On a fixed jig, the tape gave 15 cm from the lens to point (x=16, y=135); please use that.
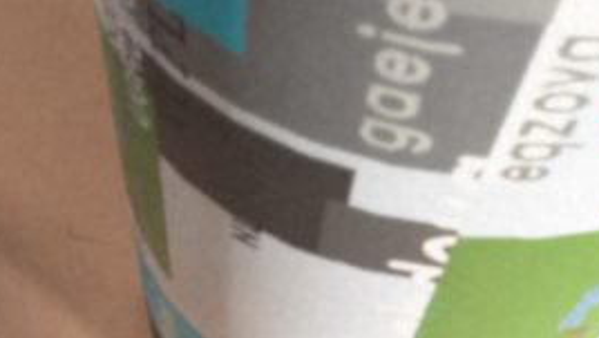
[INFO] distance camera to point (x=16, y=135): 15 cm.
